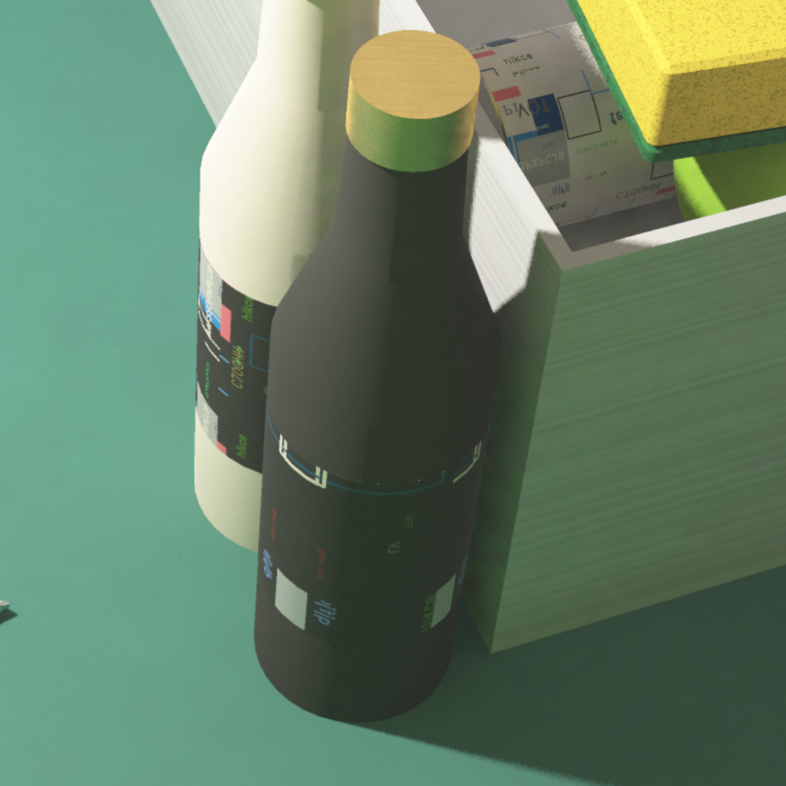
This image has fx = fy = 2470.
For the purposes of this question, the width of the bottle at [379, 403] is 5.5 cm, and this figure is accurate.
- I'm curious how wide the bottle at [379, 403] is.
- 5.5 cm
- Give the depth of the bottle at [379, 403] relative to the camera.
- approx. 58.5 cm
